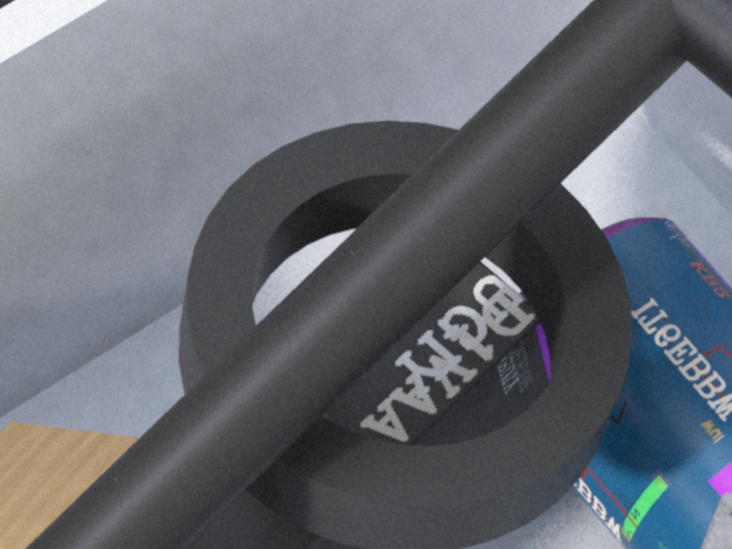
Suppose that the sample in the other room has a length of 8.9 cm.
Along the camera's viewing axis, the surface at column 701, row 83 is 91.4 cm out.
